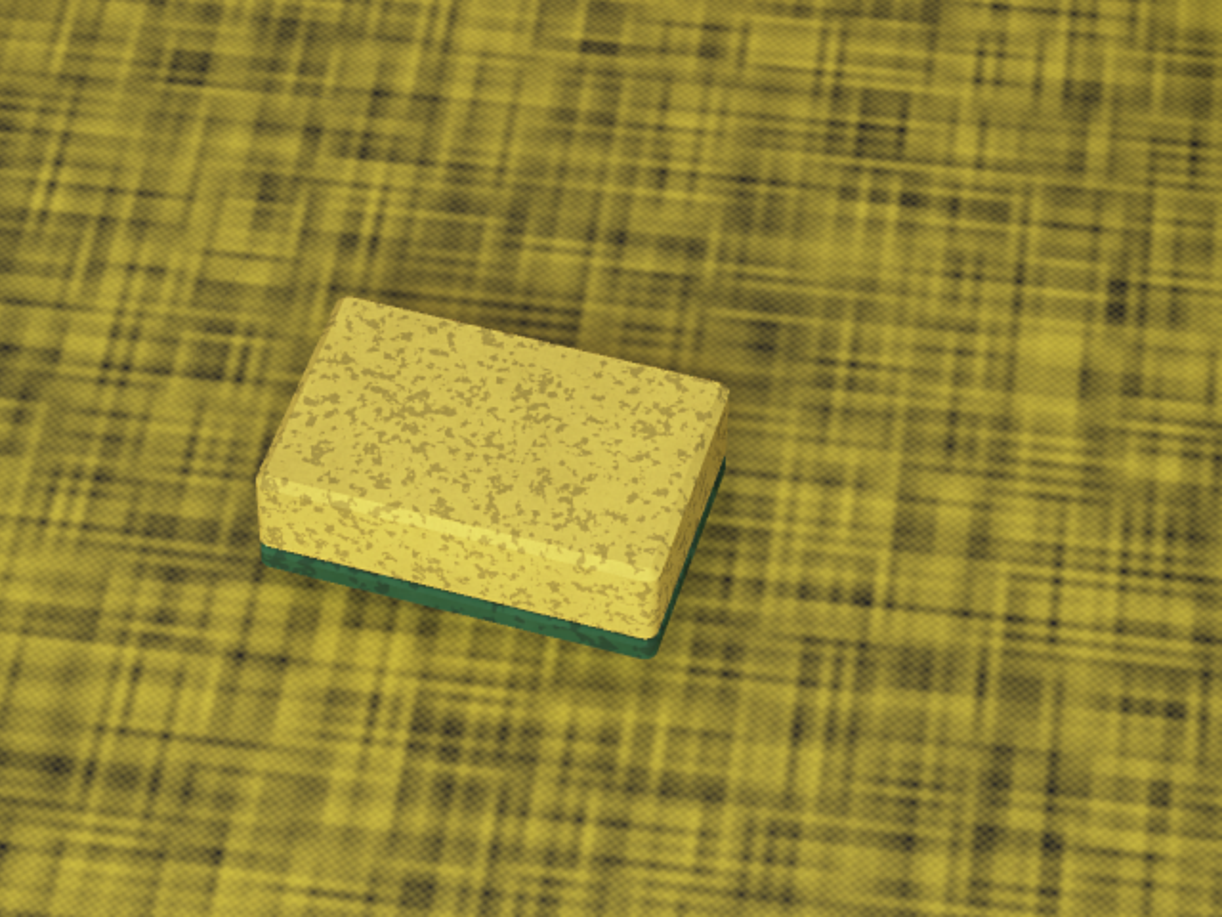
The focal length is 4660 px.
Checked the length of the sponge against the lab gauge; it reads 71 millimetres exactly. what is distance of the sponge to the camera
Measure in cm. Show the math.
Real size: about 7.1 cm, as given
Edges: (283, 422), (702, 526)
Apparent size = sqrt((702 - 283)^2 + (526 - 422)^2) = 432 px
Depth = focal length * real size / apparent size = 4660 * 7.1 / 432 = 76.6 cm
